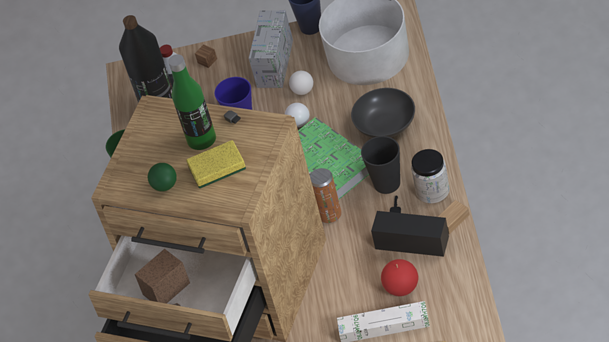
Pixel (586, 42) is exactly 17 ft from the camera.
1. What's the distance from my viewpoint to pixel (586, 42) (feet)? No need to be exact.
17
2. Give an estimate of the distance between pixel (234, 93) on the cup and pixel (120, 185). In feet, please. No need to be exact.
2
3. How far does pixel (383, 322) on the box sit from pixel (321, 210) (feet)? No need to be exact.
1
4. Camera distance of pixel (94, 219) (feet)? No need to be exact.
17
